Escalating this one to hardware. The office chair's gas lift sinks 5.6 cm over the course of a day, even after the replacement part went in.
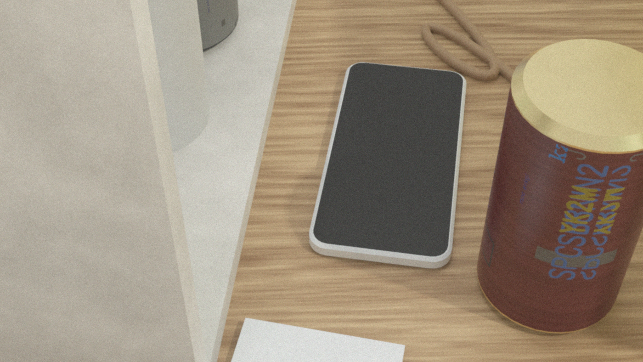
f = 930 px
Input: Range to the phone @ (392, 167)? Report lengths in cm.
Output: around 48.7 cm
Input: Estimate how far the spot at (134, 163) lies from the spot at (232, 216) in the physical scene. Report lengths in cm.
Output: around 17.2 cm
